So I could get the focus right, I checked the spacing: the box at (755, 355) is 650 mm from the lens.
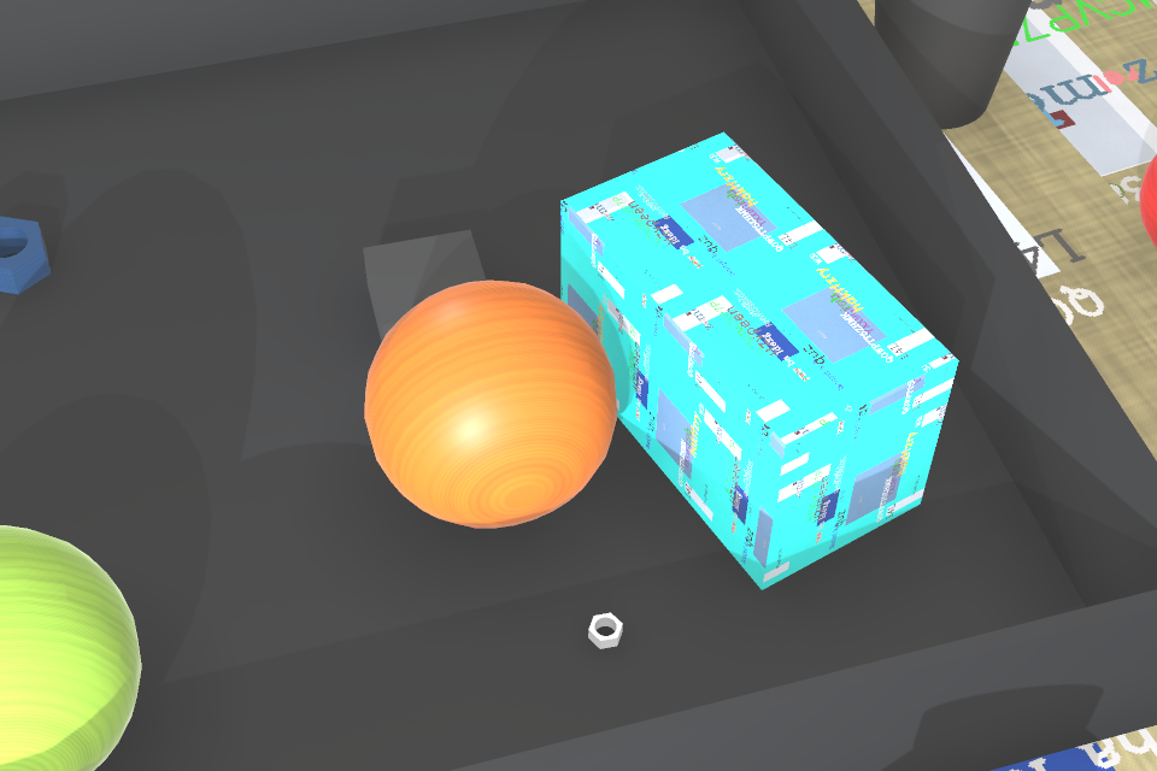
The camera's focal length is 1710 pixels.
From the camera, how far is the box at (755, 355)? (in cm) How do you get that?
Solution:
Depth ≈ 65.0 cm (from the question)
No estimate is needed, so the answer is 65.0 cm.
